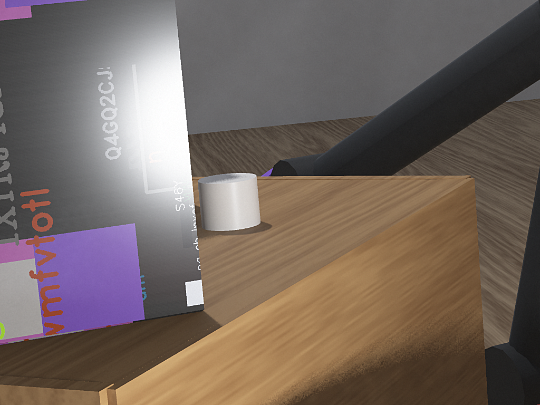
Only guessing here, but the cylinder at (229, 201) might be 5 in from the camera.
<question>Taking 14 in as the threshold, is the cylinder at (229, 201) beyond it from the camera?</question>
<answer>Yep.</answer>
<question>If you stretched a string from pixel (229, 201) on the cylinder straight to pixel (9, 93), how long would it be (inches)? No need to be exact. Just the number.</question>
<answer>8</answer>
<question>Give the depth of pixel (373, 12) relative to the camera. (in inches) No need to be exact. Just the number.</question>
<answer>140</answer>
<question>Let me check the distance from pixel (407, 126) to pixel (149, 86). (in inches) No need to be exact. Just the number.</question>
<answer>22</answer>
